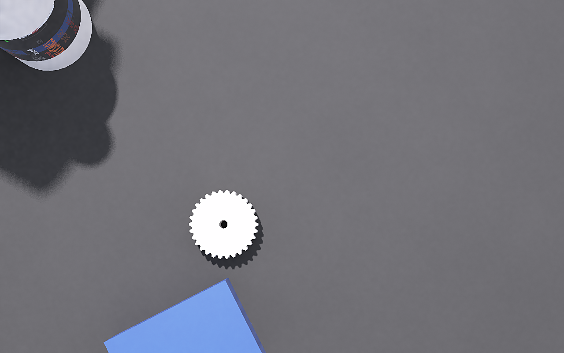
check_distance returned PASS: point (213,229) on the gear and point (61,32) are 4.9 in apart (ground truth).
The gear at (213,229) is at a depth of 20.8 in.
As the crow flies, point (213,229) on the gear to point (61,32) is 4.9 in.
